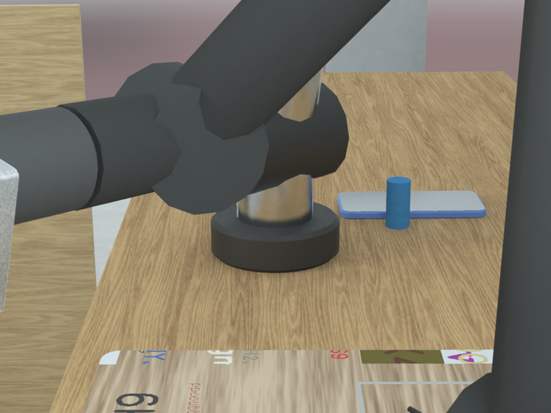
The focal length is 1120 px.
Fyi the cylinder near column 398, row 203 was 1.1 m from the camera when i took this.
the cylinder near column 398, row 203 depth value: 1.1 m
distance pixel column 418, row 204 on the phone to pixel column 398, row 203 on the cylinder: 0.06 m
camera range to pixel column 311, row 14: 0.45 m
